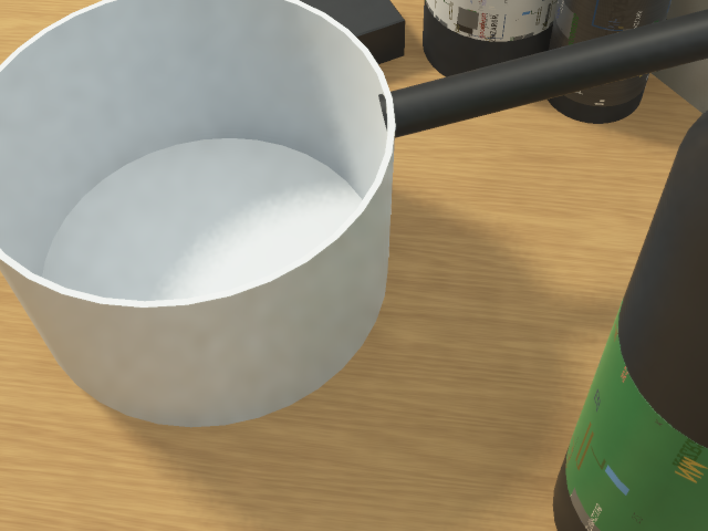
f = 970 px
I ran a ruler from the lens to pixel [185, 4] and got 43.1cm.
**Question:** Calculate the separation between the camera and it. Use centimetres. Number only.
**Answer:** 43.1

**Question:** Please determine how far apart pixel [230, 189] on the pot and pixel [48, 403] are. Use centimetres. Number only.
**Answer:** 13.5

